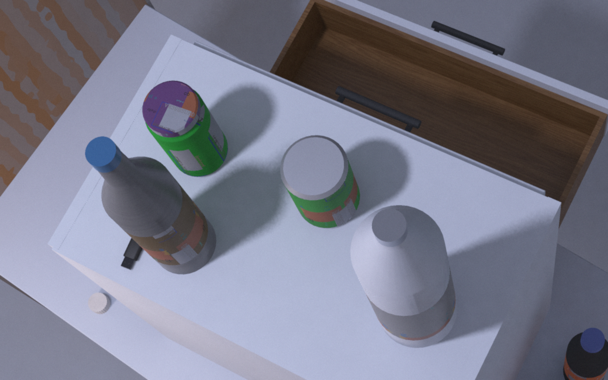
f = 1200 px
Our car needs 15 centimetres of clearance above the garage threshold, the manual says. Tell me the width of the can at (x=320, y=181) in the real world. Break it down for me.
Distance ≈ 127.7 cm
Endpoints: (289, 193), (351, 169)
Apparent span = √((351 − 289)² + (193 − 169)²) = 66 px
Real span = distance × apparent span / focal length = 127.7 × 66 / 1200 = 7.0 cm
